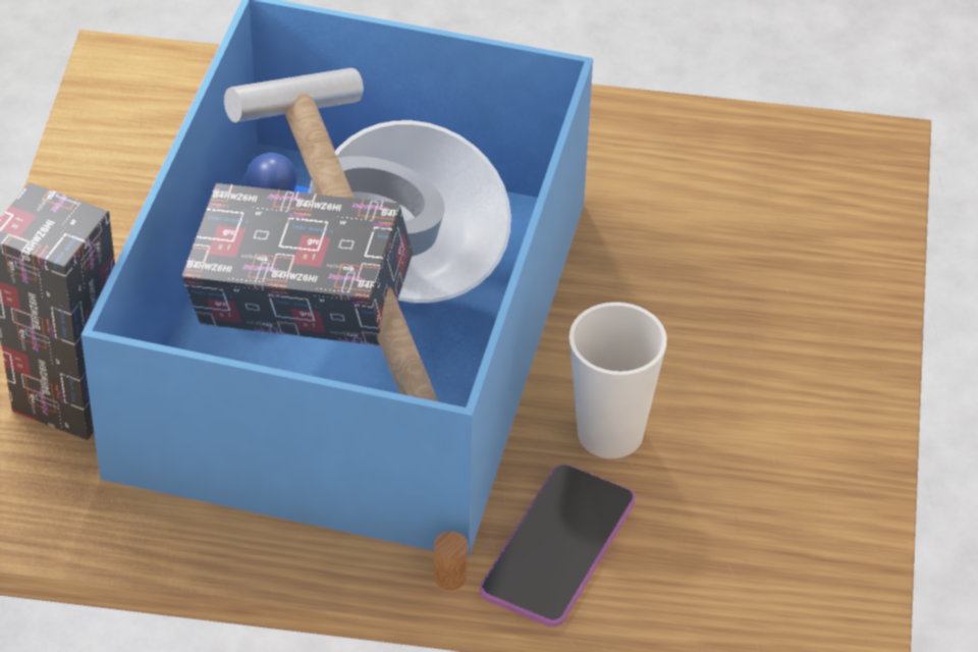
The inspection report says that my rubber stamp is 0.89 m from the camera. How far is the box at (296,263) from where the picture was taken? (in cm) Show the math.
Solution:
Actual span ≈ 10.9 cm
Edge pixels: (288, 334), (305, 193)
Apparent span = √((305 - 288)² + (334 - 193)²) = 142 px
Focal length ≈ 2780 px
Depth = focal length · actual span / apparent span = 2780 · 10.9 / 142 = 213.4 cm
